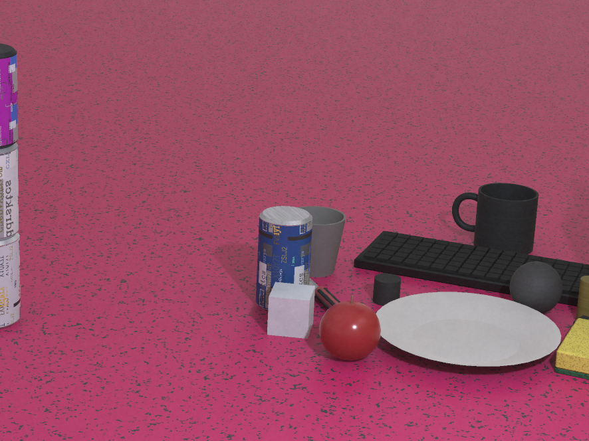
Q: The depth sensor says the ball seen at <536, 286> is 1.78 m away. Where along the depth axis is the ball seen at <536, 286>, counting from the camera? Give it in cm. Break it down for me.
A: Distance = 178.0 cm (your figure)
No estimate is needed, so the answer is 178.0 cm.
